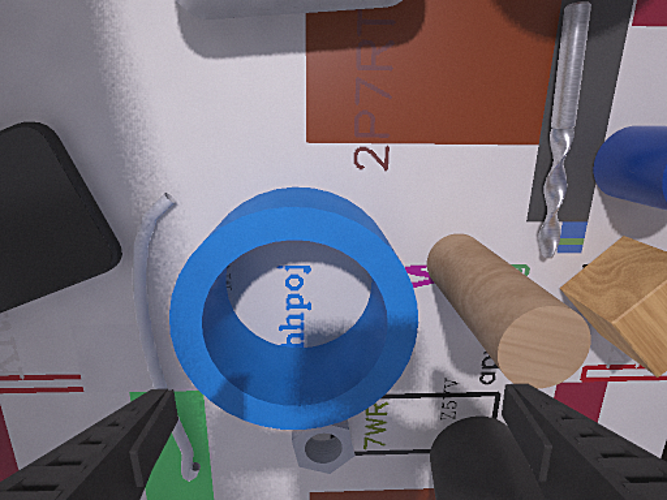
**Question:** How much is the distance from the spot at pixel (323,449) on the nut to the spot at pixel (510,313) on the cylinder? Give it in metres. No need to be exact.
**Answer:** Looks like 0.16 metres.

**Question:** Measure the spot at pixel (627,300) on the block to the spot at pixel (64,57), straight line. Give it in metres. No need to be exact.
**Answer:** That's roughly 0.27 metres.

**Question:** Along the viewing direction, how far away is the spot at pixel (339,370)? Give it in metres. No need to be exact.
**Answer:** I'd say 0.19 metres.

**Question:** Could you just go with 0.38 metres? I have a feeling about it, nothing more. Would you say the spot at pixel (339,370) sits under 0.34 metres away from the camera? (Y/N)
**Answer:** Y

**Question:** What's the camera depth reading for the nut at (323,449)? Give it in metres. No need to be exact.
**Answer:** I'd say 0.24 metres.

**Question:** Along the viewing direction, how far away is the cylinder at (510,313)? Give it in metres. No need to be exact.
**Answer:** About 0.13 metres.

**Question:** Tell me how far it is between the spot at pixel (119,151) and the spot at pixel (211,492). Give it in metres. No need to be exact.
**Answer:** My estimate is 0.21 metres.

